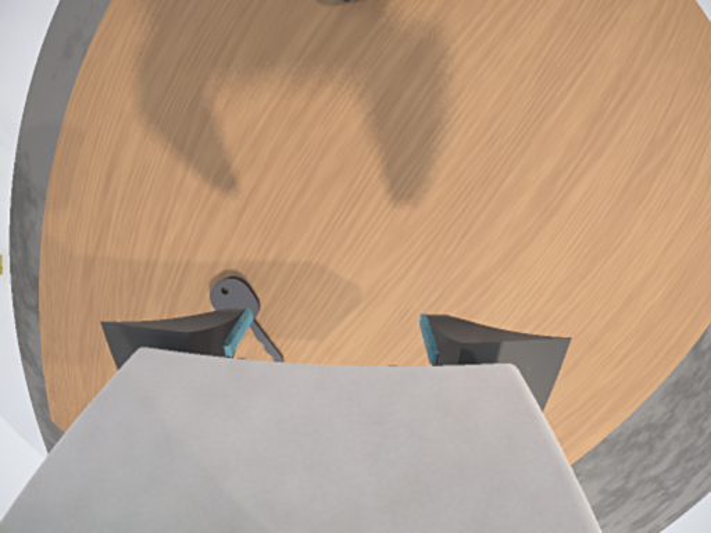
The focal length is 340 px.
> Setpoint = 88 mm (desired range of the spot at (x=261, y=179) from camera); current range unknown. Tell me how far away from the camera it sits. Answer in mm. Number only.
136
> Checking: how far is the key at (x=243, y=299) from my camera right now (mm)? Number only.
155
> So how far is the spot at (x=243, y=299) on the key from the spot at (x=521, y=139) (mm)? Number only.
144
